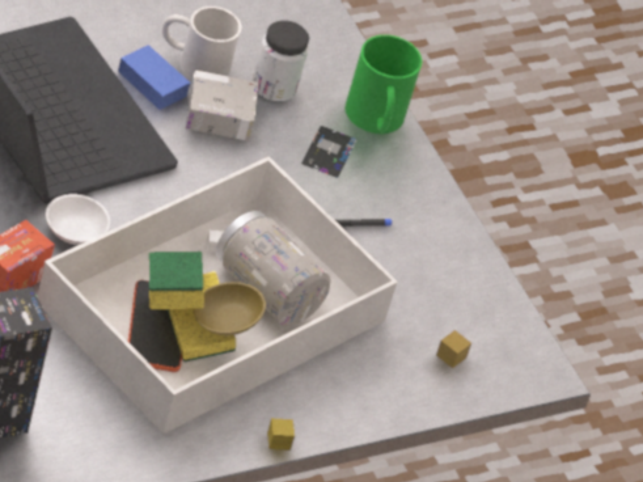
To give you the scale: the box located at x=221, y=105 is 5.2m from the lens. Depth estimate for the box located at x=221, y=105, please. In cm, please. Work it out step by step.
Depth = 520.0 cm (given)
There's nothing to calculate: the depth is 520.0 cm.
